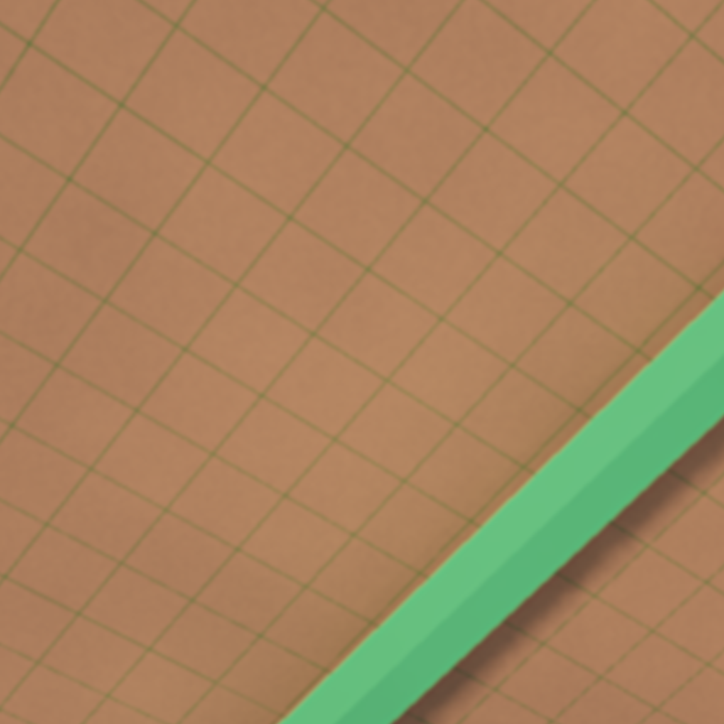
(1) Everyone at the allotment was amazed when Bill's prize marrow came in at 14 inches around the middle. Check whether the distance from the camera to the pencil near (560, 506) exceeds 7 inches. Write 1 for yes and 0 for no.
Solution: 0
